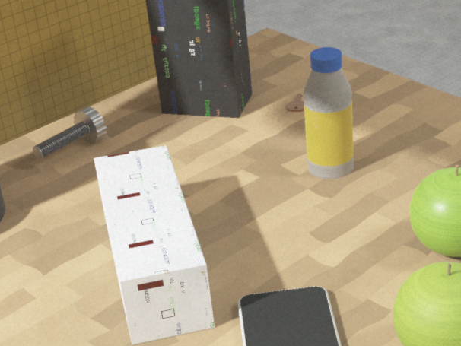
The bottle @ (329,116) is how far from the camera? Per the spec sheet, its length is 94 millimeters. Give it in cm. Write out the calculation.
True size ≈ 9.4 cm (as stated)
Opposite edges: (326, 47), (330, 178)
Size in the image = sqrt((330 - 326)^2 + (178 - 47)^2) = 131 px
Focal length ≈ 1040 px
Distance from the camera = focal length * true size / size in the image = 1040 * 9.4 / 131 = 74.6 cm
